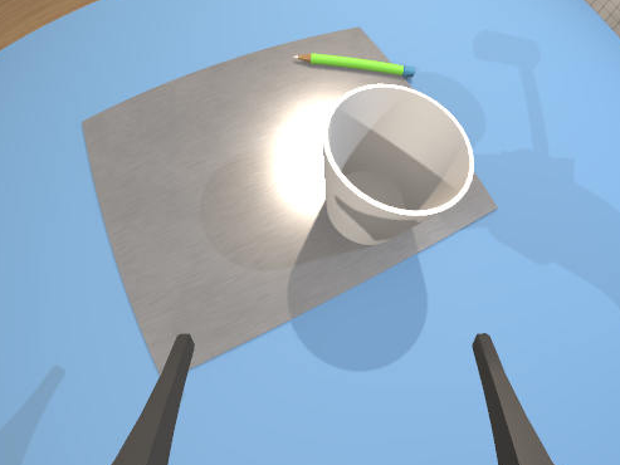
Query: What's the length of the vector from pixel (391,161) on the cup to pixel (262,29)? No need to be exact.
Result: roughly 20 cm
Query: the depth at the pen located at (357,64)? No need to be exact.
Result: roughly 31 cm
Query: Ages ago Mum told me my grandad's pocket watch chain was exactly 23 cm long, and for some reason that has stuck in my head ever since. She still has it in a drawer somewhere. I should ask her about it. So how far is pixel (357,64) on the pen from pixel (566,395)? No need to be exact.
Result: roughly 34 cm
